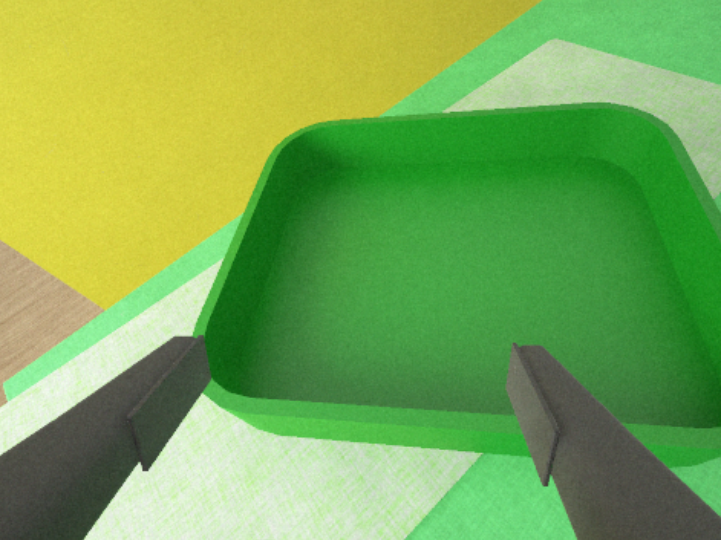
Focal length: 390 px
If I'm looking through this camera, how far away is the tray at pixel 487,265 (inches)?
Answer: 10.4 inches
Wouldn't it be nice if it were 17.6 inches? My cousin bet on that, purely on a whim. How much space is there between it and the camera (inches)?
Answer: 10.4 inches
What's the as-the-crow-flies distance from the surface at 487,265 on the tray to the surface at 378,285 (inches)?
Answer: 3 inches
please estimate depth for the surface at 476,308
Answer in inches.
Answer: 9.7 inches
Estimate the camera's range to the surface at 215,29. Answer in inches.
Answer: 21.7 inches
